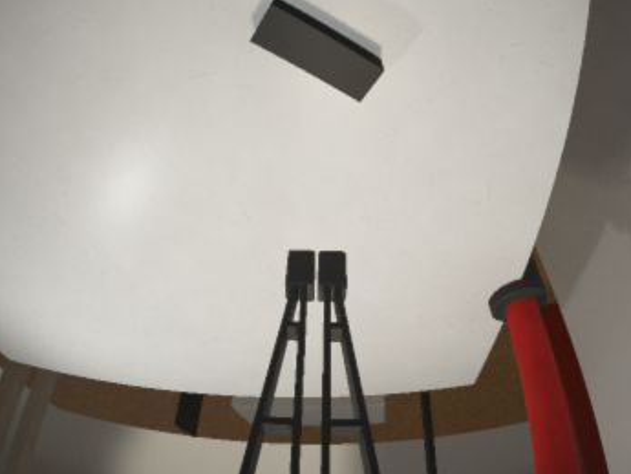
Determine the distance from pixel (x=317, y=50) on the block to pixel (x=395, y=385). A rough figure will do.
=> 27 inches
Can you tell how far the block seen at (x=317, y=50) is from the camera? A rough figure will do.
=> 10 inches
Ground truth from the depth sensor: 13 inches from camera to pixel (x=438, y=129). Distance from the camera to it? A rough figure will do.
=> 13 inches
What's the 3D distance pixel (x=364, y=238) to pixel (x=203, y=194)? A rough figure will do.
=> 7 inches
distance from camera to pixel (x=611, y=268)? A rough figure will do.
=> 24 inches
